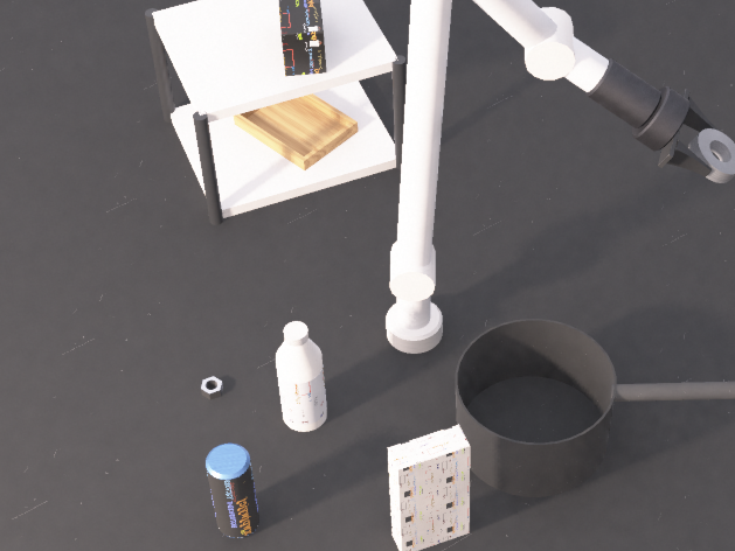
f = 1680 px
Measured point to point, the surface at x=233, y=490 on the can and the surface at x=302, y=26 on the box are 2.2 feet apart.
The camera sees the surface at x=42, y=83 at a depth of 8.7 feet.
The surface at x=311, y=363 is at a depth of 6.8 feet.
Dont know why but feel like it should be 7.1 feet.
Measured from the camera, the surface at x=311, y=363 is 6.8 feet away.
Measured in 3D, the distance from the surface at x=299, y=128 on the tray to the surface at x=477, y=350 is 1.8 feet.
